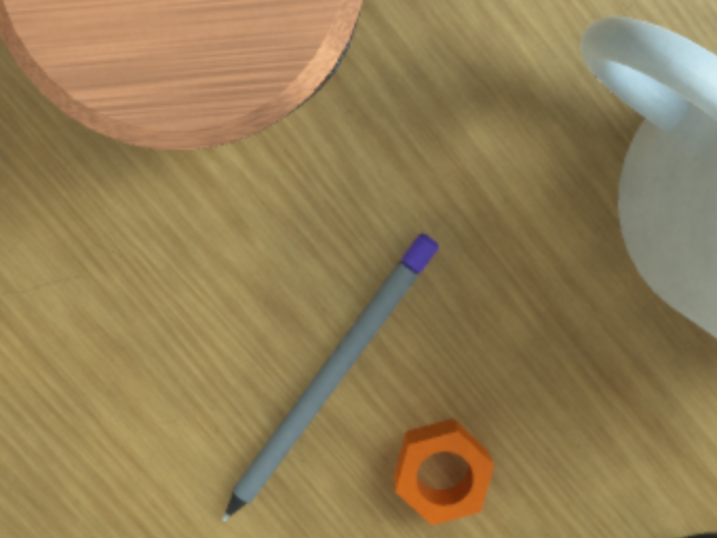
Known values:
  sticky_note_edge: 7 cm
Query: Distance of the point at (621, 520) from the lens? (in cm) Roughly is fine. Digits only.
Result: 35
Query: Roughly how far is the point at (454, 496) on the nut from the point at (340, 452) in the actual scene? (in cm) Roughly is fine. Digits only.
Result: 4
